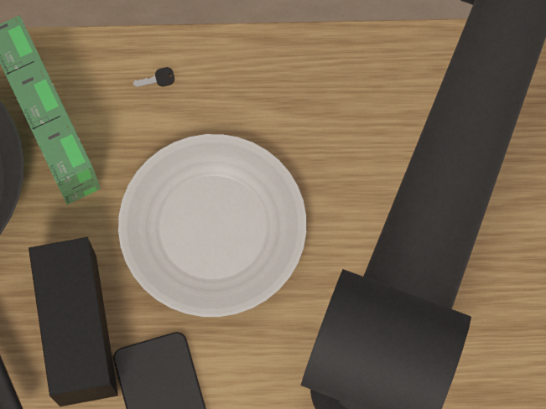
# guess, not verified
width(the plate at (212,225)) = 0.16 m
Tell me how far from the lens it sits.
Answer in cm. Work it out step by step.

Real size ≈ 19.5 cm
Opposite edges: (118, 225), (305, 225)
Size in the image = 305 − 118 = 187 px
Focal length ≈ 1500 px
Distance = focal length × real size ÷ size in the image = 1500 × 19.5 ÷ 187 = 156.4 cm
